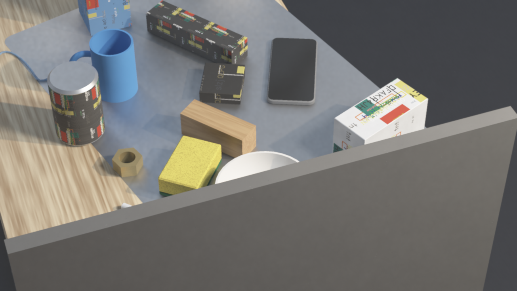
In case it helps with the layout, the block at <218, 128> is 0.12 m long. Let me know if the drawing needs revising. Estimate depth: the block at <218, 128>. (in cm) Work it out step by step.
Physical span = 12.0 cm (your figure)
Opposite edges: (180, 113), (255, 146)
Span in the image = √((255 - 180)² + (146 - 113)²) = 82 px
Focal length ≈ 1150 px
Distance from the camera = focal length × physical span / span in the image = 1150 × 12.0 / 82 = 168.3 cm
